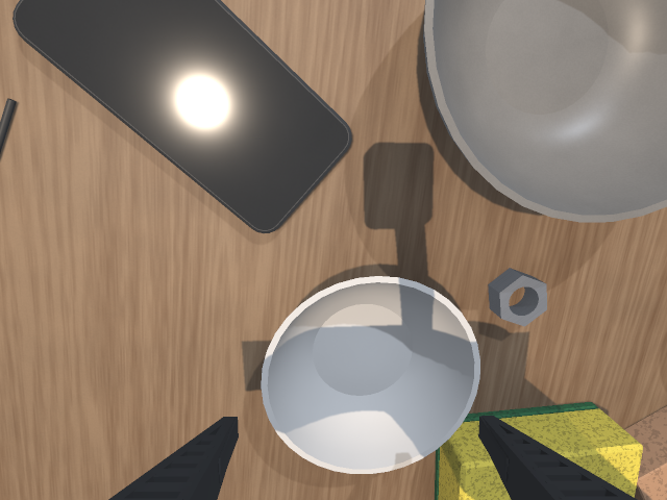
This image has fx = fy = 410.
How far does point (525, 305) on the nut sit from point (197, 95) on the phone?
0.198 metres
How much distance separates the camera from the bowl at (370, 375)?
0.229 metres
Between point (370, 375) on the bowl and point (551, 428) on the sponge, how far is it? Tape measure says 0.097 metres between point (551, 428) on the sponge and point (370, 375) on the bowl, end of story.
0.097 metres
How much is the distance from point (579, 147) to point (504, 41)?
0.057 metres
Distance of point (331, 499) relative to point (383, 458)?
0.061 metres
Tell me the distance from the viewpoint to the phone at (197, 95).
0.165 metres
